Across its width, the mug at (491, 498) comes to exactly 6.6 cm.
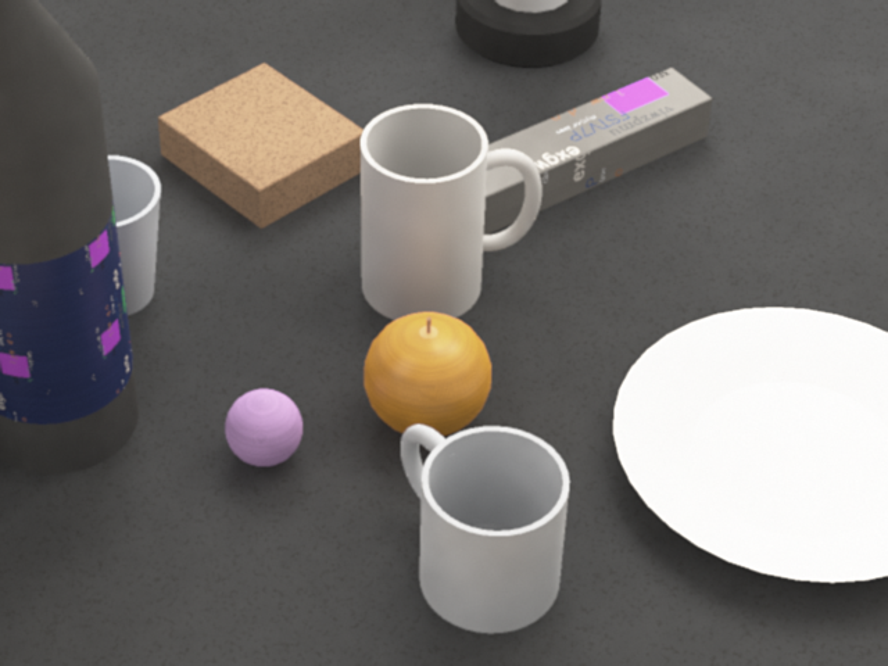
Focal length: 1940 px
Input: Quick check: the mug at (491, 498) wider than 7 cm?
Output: nope
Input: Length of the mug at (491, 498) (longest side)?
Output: ~9.6 cm
